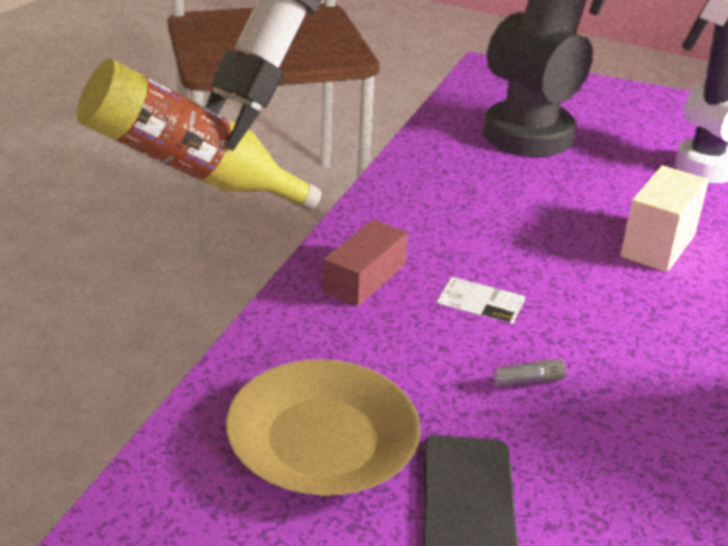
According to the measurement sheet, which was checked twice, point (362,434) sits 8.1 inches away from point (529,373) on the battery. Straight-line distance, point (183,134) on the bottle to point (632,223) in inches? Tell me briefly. Straight line: 23.5 inches.
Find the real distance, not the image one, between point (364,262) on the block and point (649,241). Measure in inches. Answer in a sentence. I get 15.1 inches.
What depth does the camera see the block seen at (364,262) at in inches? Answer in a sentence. The depth is 49.7 inches.
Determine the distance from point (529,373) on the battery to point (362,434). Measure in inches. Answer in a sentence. It comes to 8.1 inches.
